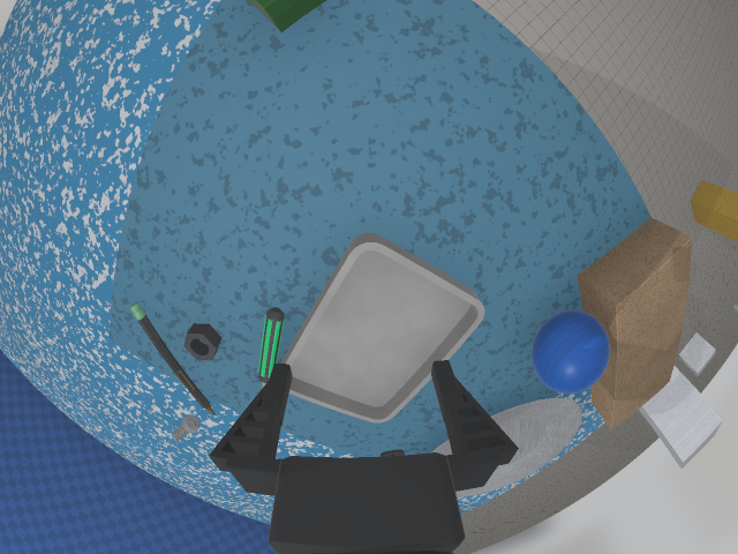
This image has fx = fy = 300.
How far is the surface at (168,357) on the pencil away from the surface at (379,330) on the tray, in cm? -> 18.1 cm
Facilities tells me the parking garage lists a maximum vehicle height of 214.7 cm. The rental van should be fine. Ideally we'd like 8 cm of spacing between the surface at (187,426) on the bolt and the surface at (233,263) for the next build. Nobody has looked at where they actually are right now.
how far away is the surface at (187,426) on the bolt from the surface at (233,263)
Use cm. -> 19.5 cm
